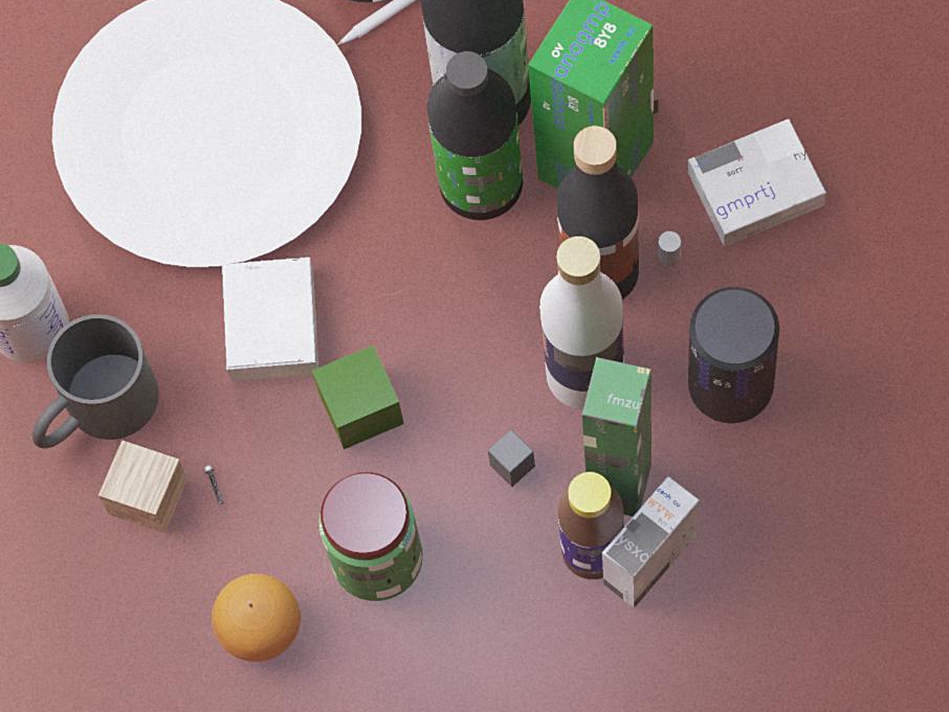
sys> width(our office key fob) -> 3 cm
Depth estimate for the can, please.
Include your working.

True size ≈ 6.3 cm
Edges: (689, 353), (776, 356)
Size in the image = √((776 − 689)² + (356 − 353)²) = 87 px
Focal length ≈ 3110 px
Depth = focal length × true size ÷ size in the image = 3110 × 6.3 ÷ 87 = 225.2 cm
